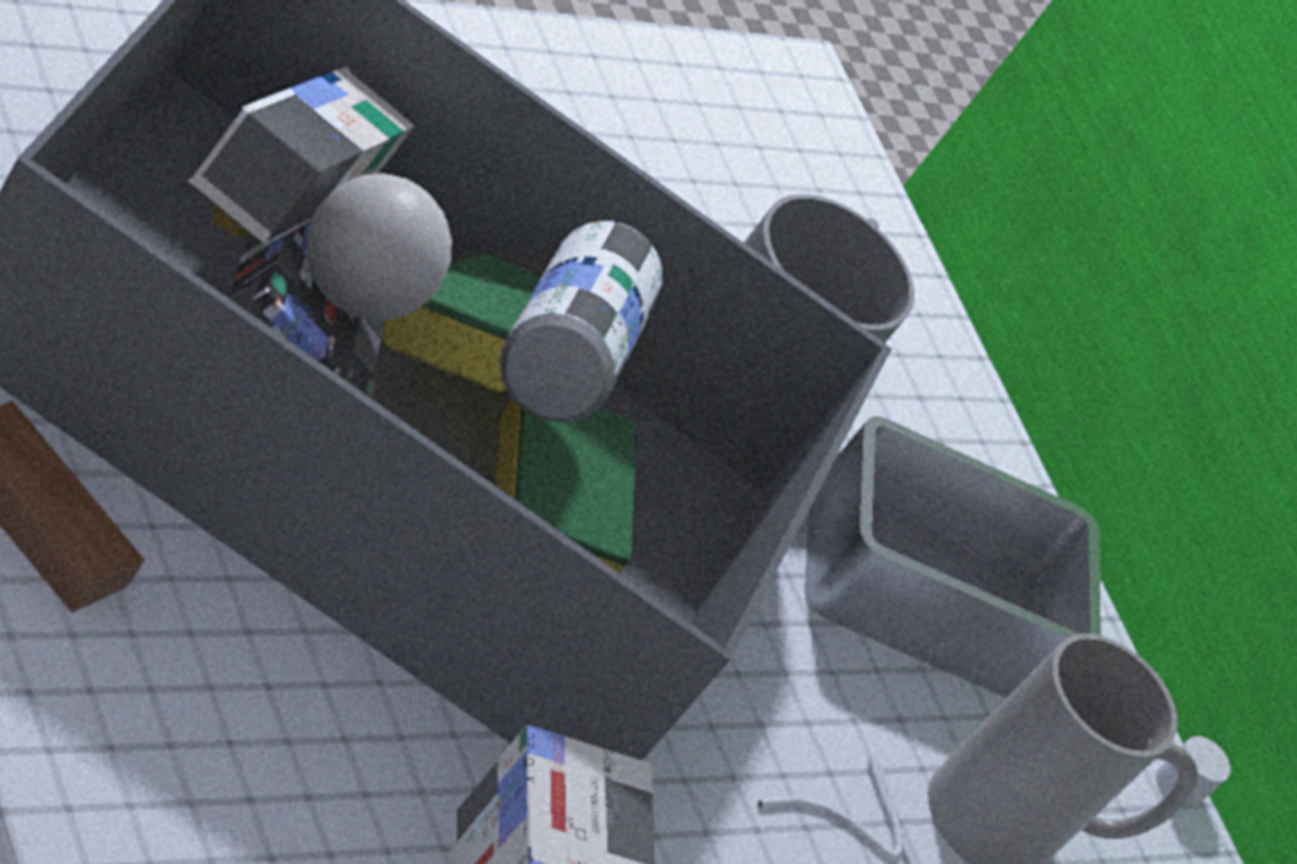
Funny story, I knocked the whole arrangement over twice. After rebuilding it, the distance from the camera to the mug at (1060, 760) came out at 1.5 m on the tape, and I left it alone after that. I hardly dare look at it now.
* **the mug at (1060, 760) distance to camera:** 1.5 m
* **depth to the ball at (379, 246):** 1.4 m
